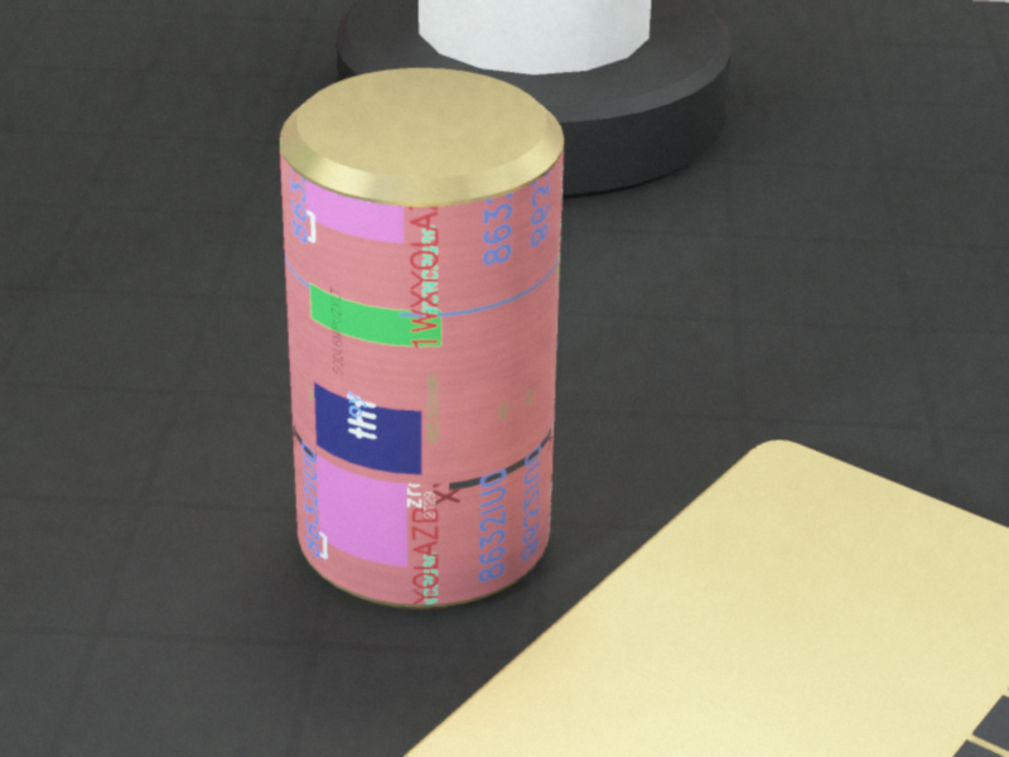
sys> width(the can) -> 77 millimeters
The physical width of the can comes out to 77 millimeters.
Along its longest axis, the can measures 159 millimeters.
